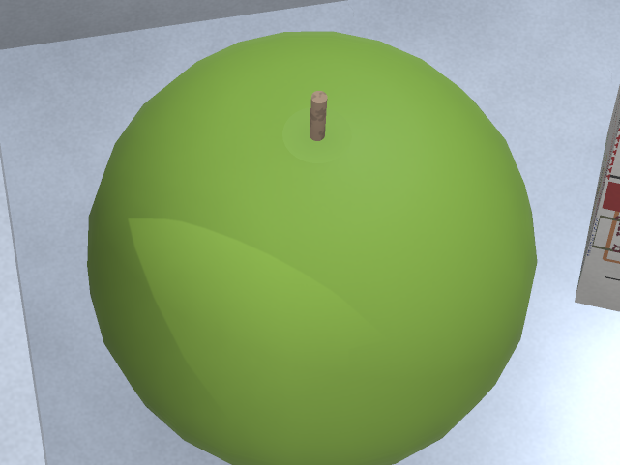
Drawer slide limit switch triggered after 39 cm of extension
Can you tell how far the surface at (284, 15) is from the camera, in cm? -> It's about 45 cm away.
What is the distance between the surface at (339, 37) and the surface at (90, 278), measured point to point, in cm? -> The distance is about 6 cm.
